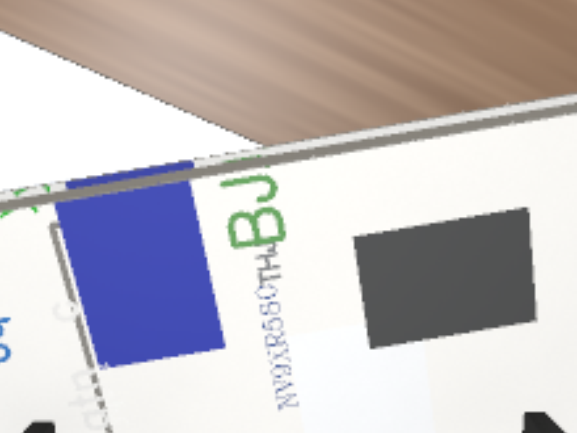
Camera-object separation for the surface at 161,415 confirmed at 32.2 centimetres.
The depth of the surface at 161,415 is 32.2 centimetres.
